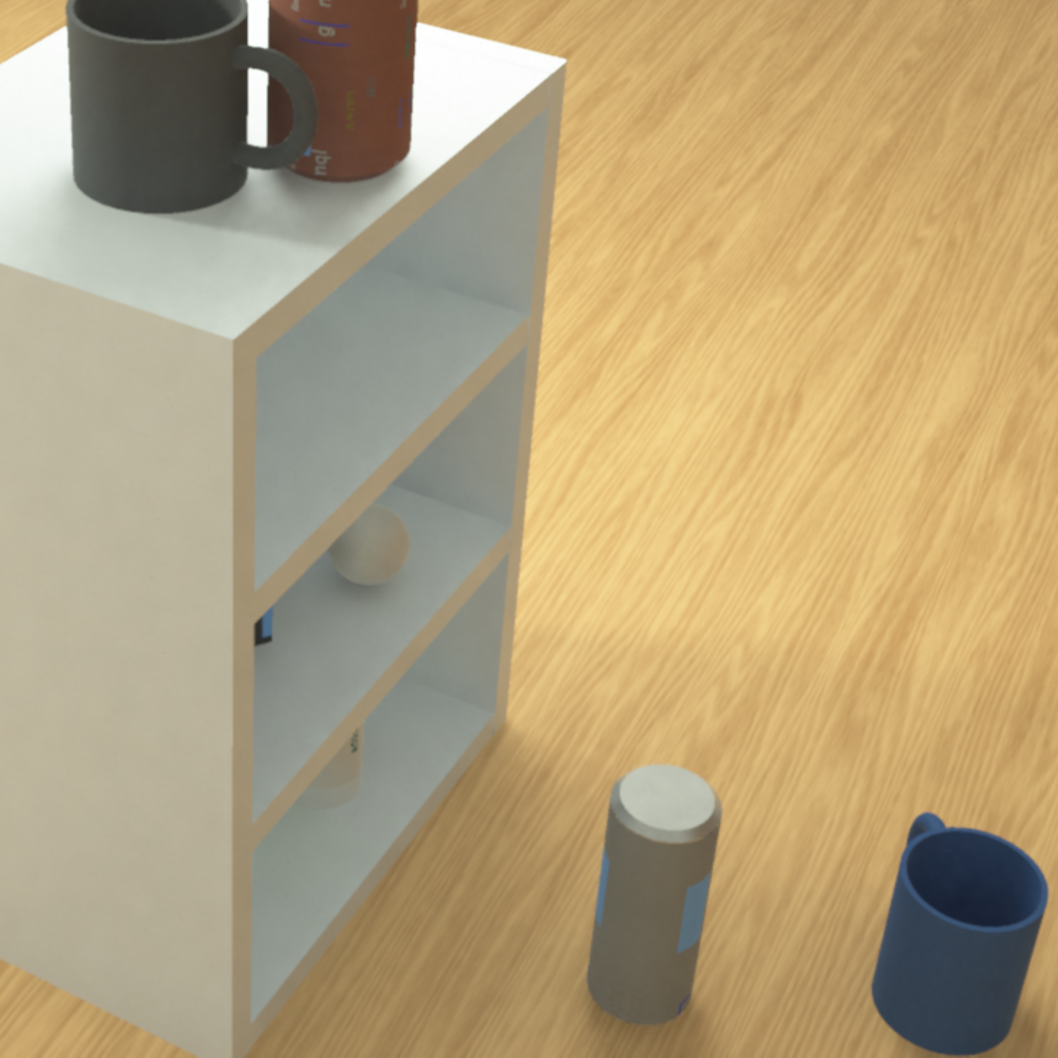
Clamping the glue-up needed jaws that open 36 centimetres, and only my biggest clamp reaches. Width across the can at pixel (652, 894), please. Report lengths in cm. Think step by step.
Distance ≈ 105.9 cm
Endpoints: (598, 887), (706, 902)
Apparent span = sqrt((706 - 598)^2 + (902 - 887)^2) = 109 px
Focal length ≈ 2190 px
Real span = distance * apparent span / focal length = 105.9 * 109 / 2190 = 5.3 cm
